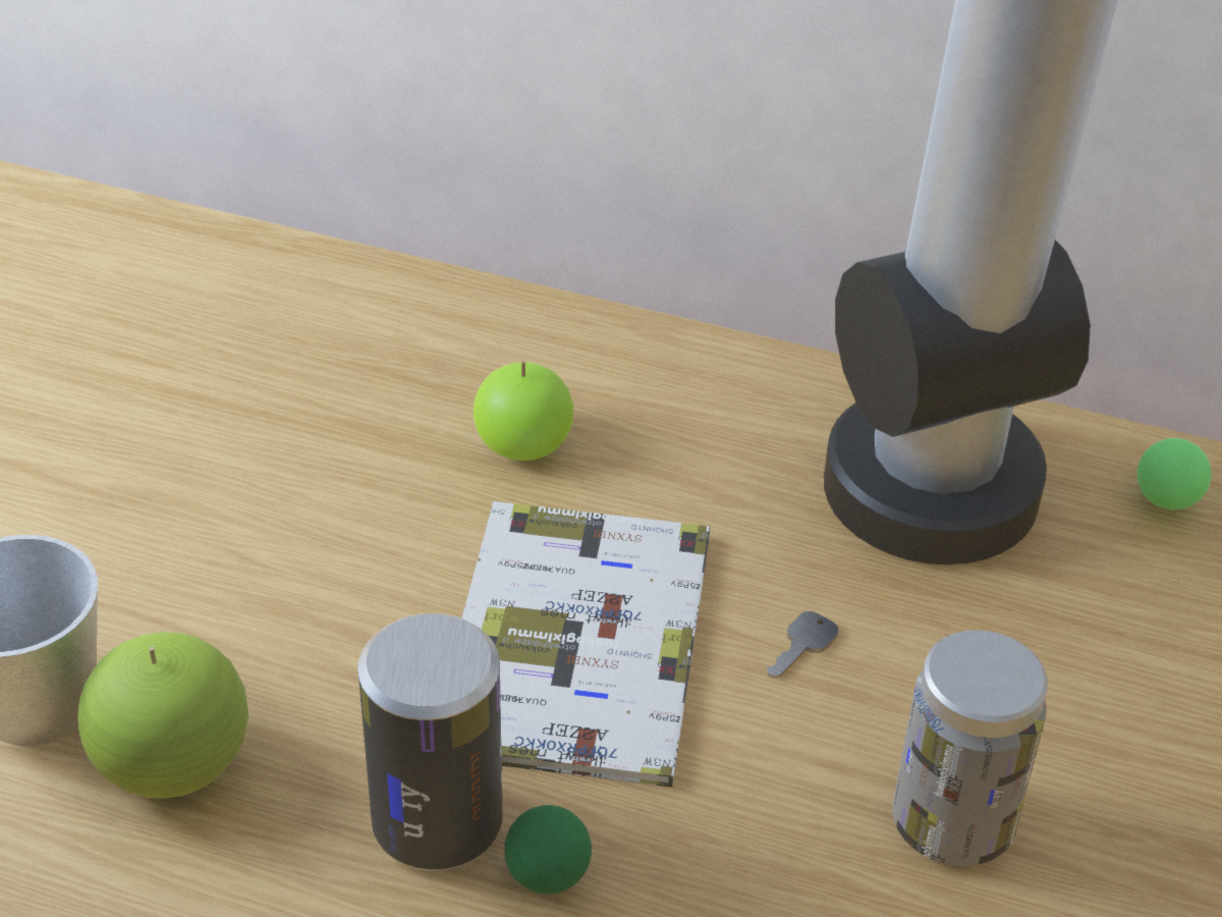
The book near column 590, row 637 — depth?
The camera is 109.3 centimetres from the book near column 590, row 637.
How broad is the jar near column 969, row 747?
6.2 centimetres wide.
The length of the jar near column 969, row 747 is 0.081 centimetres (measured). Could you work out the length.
It looks closer to 12.2 centimetres, so I'd double-check that 0.081 centimetres.
